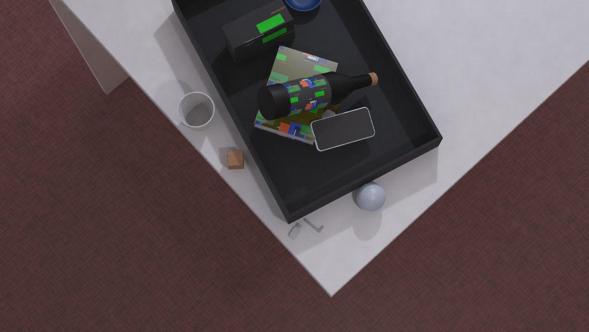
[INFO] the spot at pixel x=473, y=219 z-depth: 3.23 m
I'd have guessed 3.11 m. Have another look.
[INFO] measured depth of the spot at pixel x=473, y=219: 3.23 m
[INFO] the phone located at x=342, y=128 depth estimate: 2.28 m
